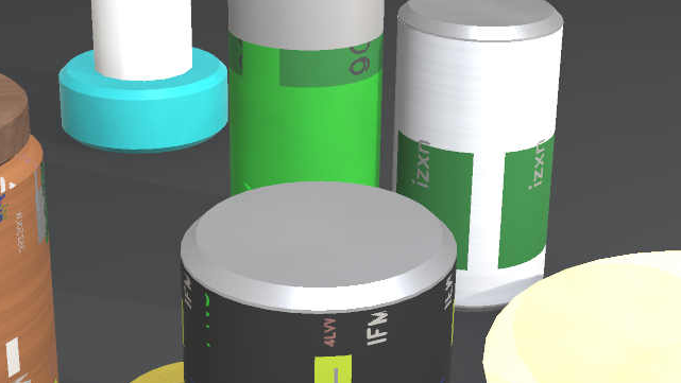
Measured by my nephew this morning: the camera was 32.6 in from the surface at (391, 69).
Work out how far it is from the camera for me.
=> 32.6 in
